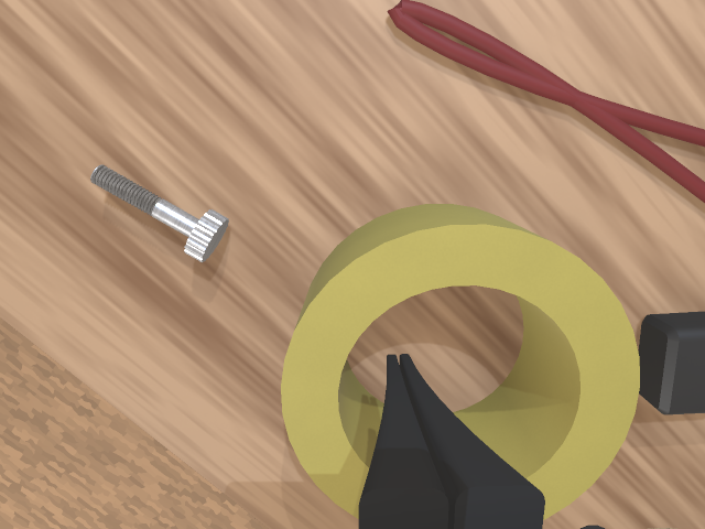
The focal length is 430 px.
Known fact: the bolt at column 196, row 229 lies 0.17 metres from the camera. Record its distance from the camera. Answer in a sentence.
Measured from the camera, the bolt at column 196, row 229 is 0.17 metres away.

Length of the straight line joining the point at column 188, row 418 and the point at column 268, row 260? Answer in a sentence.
The direct distance between the point at column 188, row 418 and the point at column 268, row 260 works out to 0.092 metres.

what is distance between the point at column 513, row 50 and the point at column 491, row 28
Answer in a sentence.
The straight-line distance between the point at column 513, row 50 and the point at column 491, row 28 is 0.013 metres.

